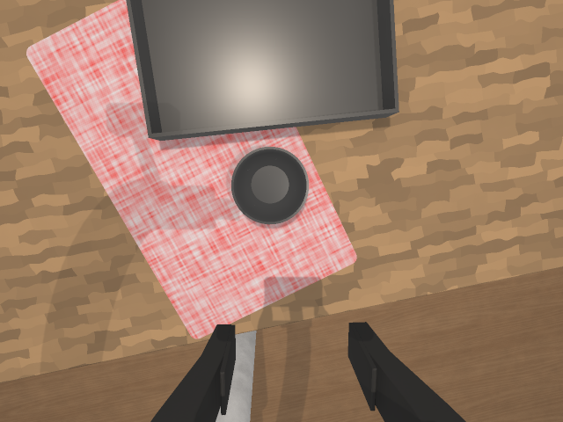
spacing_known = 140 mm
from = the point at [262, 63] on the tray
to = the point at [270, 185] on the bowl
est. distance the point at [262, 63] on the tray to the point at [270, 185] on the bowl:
140 mm
